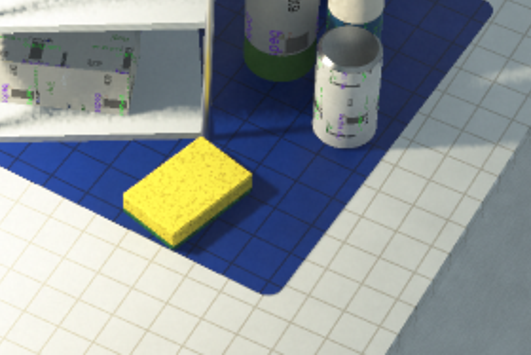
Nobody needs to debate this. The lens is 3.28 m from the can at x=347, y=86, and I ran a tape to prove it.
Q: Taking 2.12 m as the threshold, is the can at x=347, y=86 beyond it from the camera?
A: yes
